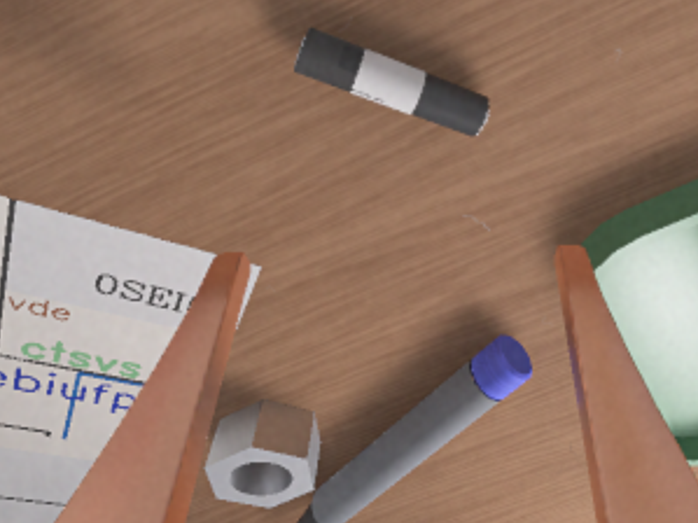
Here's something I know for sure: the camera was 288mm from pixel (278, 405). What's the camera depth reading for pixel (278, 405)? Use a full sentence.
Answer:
The depth of pixel (278, 405) is 288mm.
